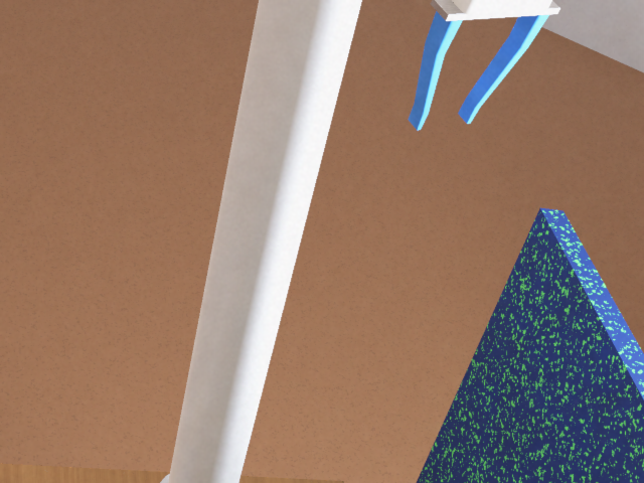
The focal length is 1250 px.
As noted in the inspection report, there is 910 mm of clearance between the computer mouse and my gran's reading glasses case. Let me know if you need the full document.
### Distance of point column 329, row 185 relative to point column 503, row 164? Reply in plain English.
It comes to 509 mm.

